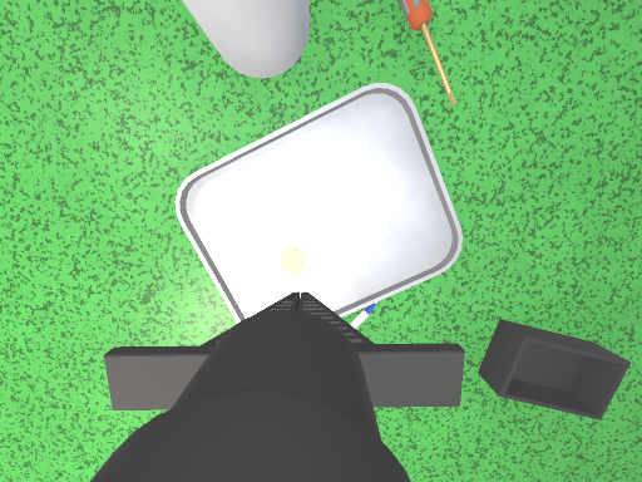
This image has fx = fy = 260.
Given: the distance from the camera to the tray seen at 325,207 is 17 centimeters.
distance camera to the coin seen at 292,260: 17 centimeters
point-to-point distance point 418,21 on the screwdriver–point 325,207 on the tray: 12 centimeters
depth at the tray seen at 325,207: 17 centimeters
